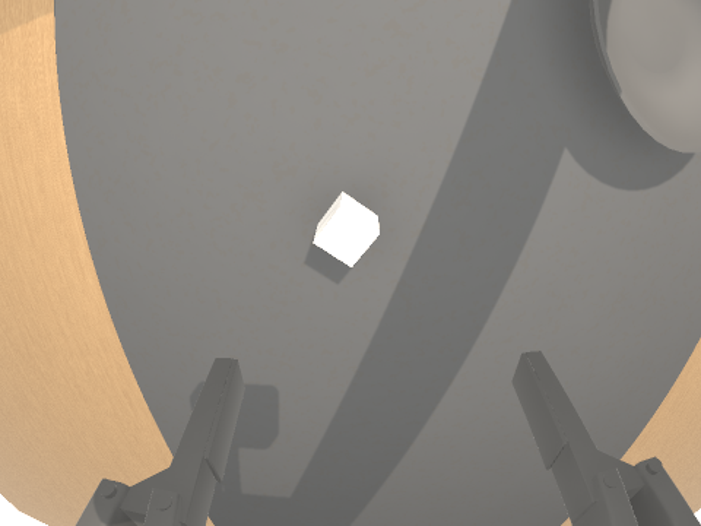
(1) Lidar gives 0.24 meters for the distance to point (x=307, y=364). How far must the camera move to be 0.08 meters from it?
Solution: That comes to 0.16 meters.
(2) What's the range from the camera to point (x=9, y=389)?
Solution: Depth: 1.273 meters.
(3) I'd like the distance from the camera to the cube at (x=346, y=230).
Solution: It's 0.172 meters away.
